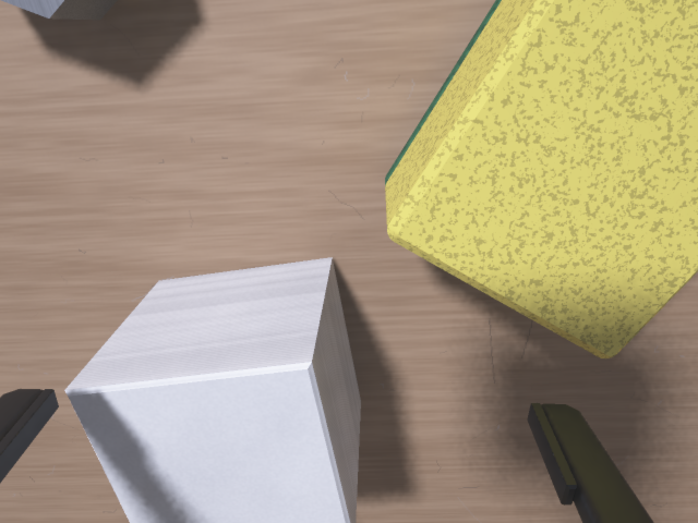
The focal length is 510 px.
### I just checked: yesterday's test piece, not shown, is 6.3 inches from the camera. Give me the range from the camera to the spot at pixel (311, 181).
about 5.2 inches

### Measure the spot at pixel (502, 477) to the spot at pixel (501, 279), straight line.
about 4 inches

